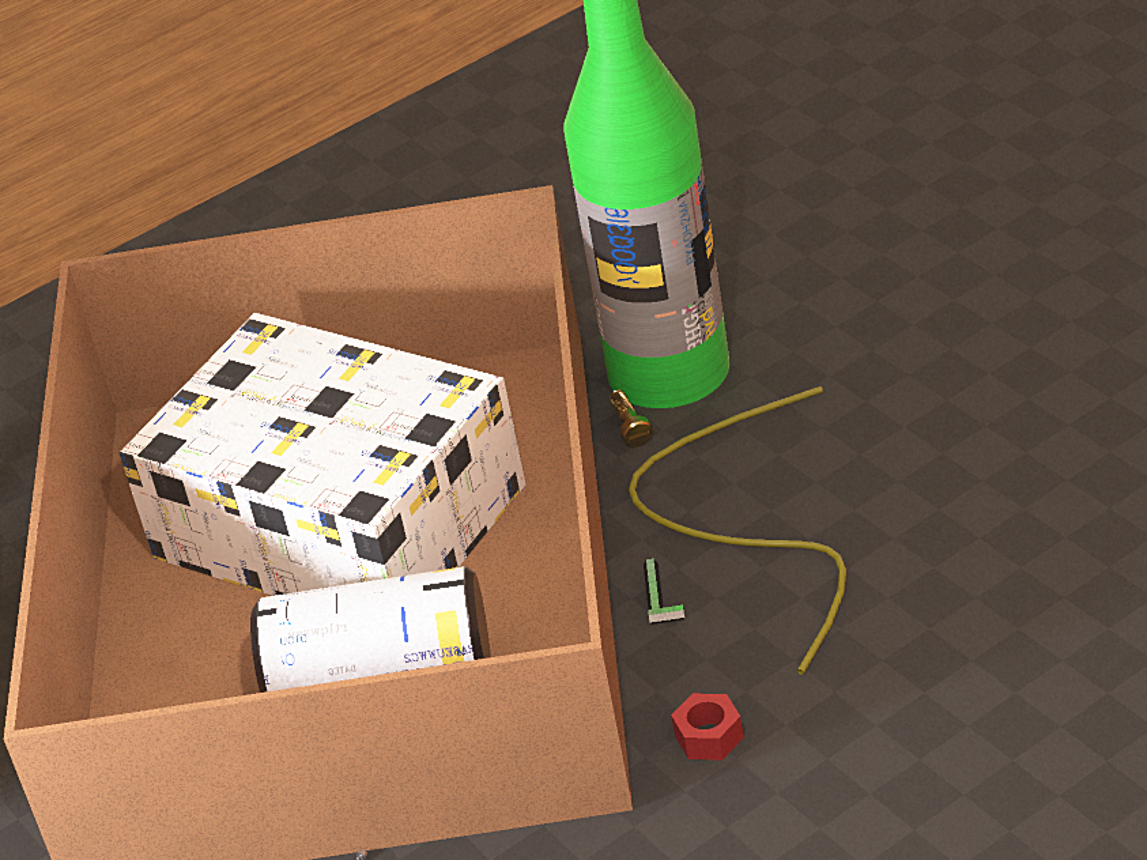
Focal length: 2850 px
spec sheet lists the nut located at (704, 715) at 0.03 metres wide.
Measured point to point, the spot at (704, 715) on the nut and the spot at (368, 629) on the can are 0.16 metres apart.
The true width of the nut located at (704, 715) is 0.03 metres.
